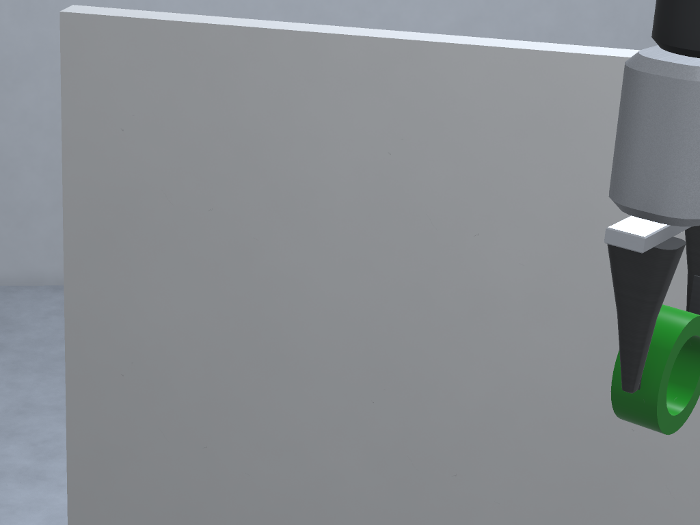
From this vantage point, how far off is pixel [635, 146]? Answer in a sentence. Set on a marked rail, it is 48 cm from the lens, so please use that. The z-distance from the camera to pixel [635, 146] is 48 cm.
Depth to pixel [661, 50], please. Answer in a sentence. The distance between the lens and pixel [661, 50] is 48.6 cm.
